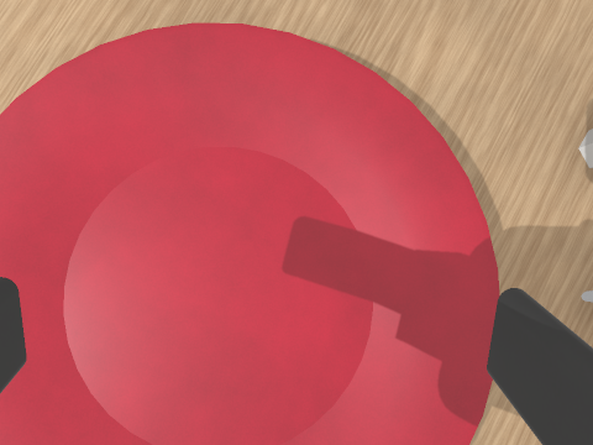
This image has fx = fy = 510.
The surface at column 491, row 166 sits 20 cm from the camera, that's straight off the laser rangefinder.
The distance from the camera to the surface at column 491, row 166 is 20 cm.
